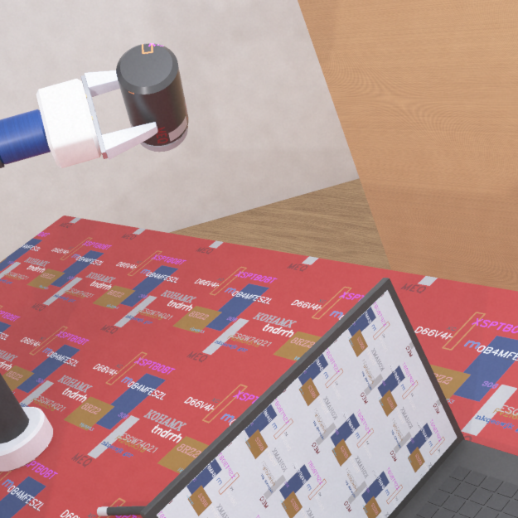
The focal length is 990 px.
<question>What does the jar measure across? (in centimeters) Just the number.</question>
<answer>7</answer>
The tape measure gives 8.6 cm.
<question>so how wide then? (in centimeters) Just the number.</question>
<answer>8.6</answer>
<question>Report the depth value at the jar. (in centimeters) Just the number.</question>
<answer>141.3</answer>
